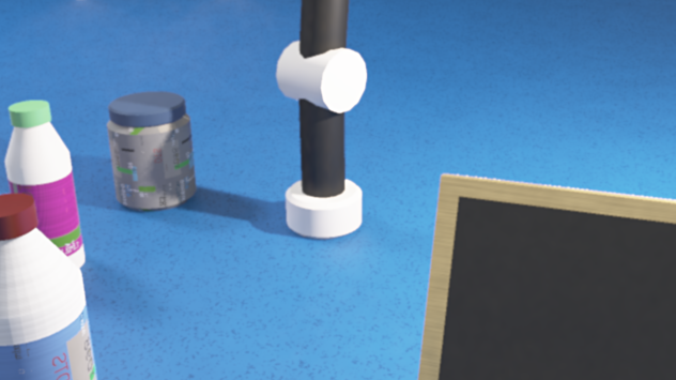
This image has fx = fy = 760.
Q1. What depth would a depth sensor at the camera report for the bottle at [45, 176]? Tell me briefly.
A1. The camera is 59.9 cm from the bottle at [45, 176].

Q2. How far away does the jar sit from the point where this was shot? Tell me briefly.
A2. The depth is 71.5 cm.

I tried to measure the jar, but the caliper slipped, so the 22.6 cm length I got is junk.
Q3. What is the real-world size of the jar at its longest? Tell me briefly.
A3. around 11.6 cm

